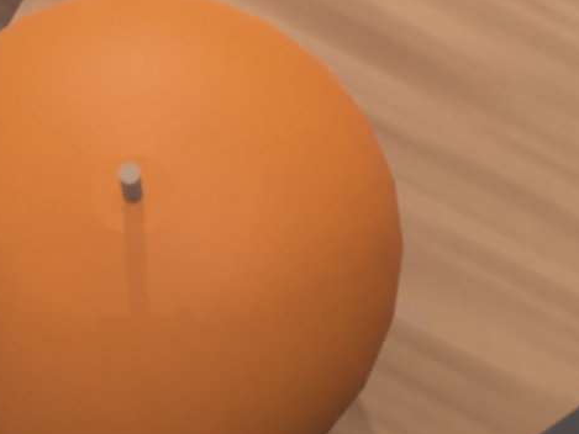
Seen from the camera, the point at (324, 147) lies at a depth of 33.5 centimeters.
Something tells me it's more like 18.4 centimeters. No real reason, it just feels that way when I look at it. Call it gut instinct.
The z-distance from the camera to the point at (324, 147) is 33.5 centimeters.
